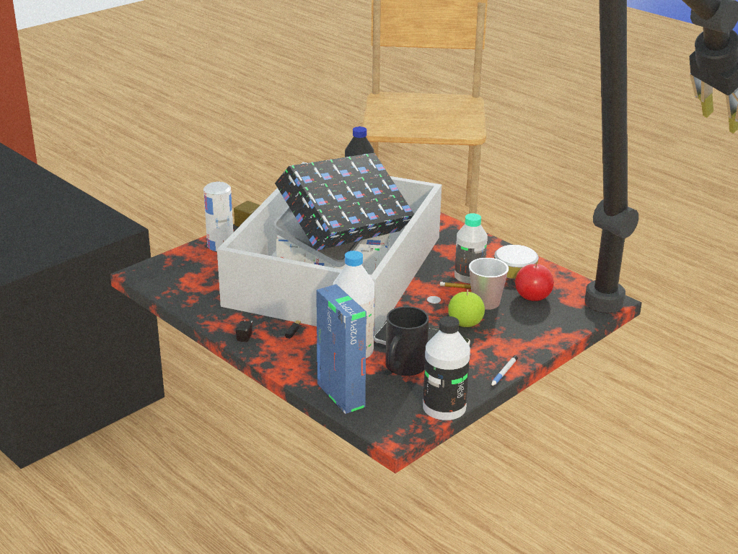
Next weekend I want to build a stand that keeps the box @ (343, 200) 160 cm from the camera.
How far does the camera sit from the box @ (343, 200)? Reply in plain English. The distance between the lens and the box @ (343, 200) is 206 cm.
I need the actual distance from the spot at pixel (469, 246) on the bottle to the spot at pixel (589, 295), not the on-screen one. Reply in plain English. A straight line from the spot at pixel (469, 246) on the bottle to the spot at pixel (589, 295) would be 24 cm long.
